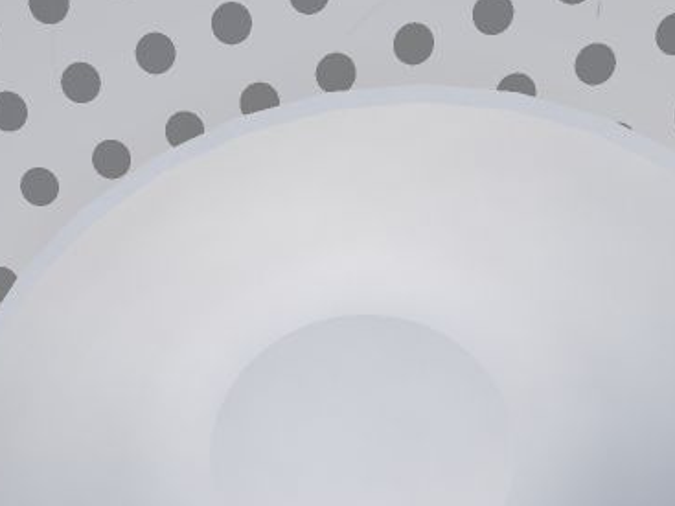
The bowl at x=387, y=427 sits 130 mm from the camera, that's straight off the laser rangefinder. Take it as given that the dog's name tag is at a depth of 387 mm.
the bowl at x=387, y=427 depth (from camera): 130 mm
